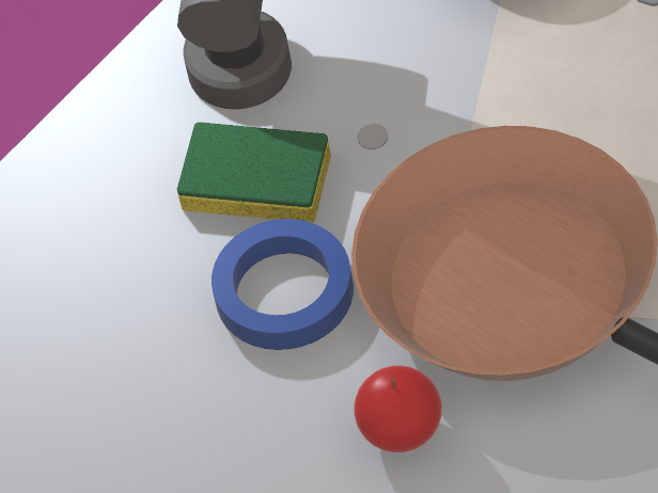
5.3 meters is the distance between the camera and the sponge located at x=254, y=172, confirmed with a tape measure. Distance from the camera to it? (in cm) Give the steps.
Distance ≈ 530.0 cm (your figure)
There's nothing to calculate: the depth is 530.0 cm.
